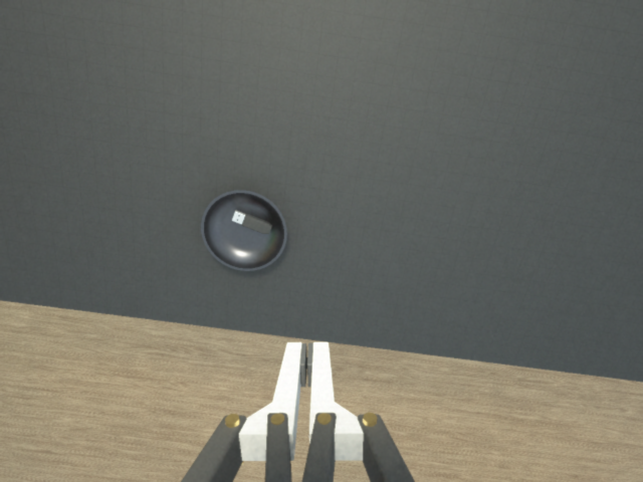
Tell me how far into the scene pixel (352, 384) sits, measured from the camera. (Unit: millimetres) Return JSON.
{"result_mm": 1586}

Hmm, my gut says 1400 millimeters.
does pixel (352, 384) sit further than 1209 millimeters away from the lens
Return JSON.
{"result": true}

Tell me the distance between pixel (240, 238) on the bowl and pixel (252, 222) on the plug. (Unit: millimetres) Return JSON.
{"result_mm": 31}

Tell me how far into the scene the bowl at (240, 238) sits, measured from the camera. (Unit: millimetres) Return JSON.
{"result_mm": 450}

